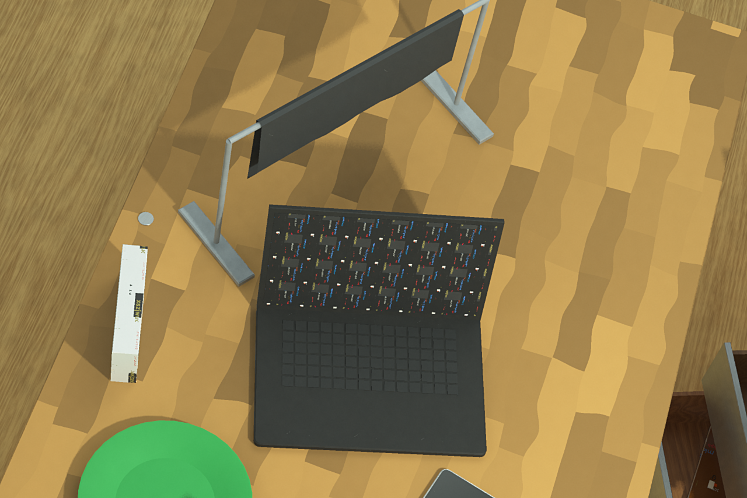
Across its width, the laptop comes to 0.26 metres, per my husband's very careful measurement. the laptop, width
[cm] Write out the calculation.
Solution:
True size ≈ 26.0 cm (your figure)
No estimate is needed, so the answer is 26.0 cm.
